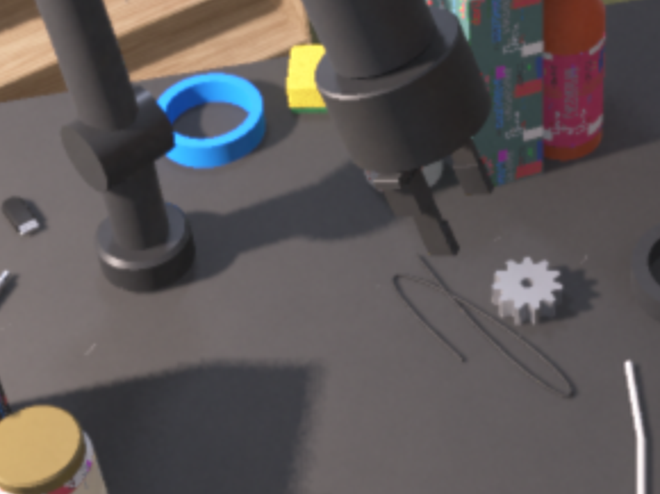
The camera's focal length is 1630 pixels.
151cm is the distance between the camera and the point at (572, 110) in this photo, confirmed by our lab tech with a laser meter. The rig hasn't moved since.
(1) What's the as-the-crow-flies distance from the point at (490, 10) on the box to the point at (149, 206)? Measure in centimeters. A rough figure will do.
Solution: 34
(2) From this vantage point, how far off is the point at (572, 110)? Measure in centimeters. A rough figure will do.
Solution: 151
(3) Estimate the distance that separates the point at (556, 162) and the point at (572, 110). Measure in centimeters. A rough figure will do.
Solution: 7
